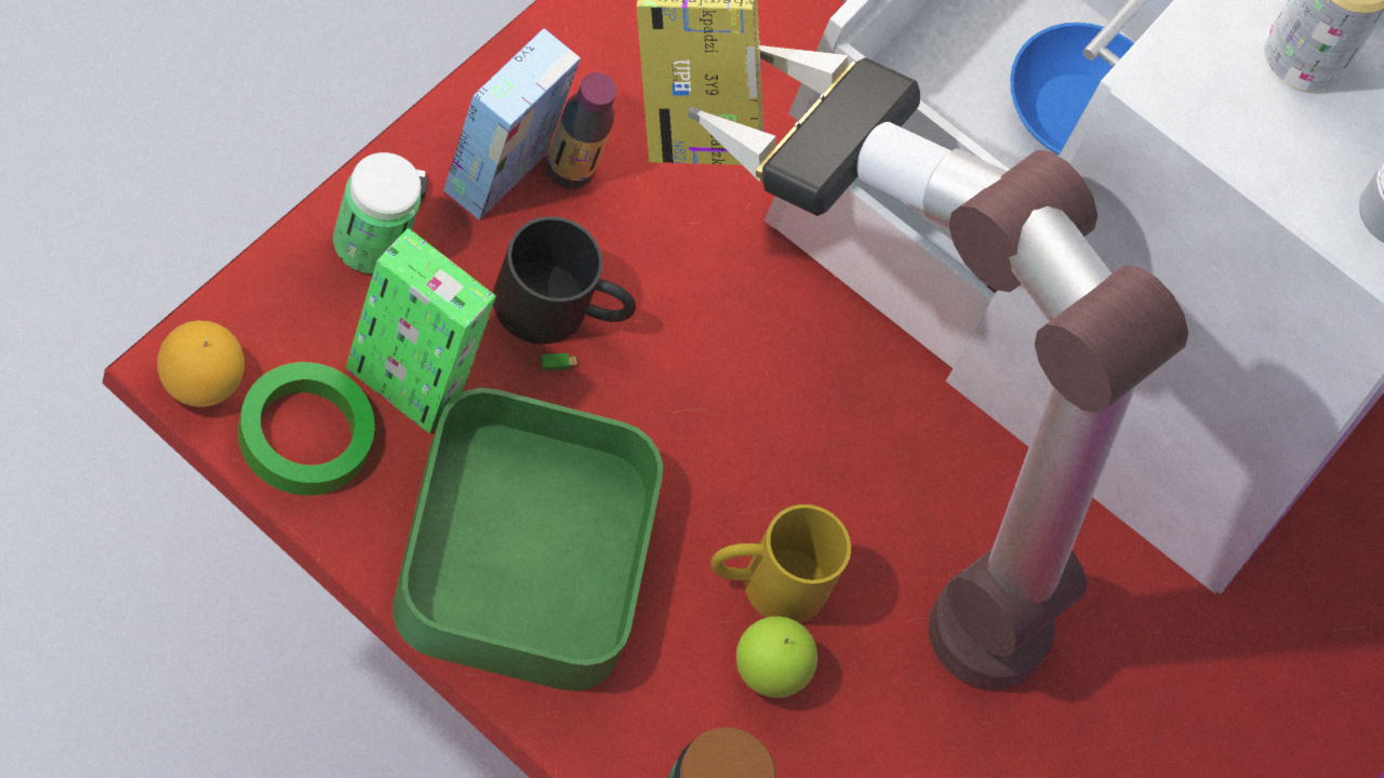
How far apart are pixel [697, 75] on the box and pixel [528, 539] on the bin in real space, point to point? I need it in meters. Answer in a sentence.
I get 0.41 m.
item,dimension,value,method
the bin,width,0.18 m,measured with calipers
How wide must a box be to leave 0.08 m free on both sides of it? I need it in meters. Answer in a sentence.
Going by the figure you gave, it's 0.34 m.
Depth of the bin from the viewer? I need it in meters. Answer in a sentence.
It's 3.25 m away.
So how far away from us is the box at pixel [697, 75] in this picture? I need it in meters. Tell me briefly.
Depth: 3.12 m.
